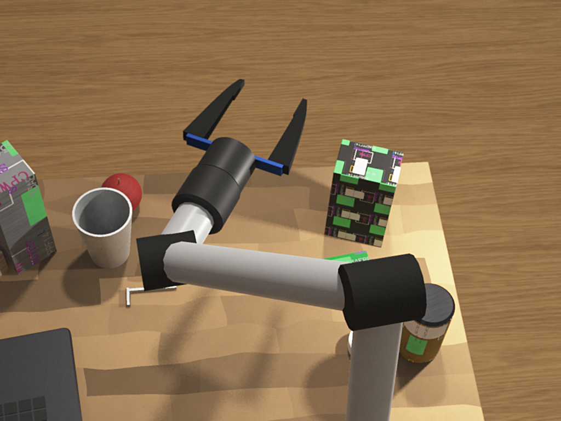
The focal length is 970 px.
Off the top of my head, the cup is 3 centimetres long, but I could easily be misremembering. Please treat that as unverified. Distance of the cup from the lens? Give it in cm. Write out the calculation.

Actual size ≈ 11.9 cm
Edges: (91, 190), (125, 260)
Size in the image = √((125 − 91)² + (260 − 190)²) = 78 px
Distance = focal length × actual size ÷ size in the image = 970 × 11.9 ÷ 78 = 148.0 cm
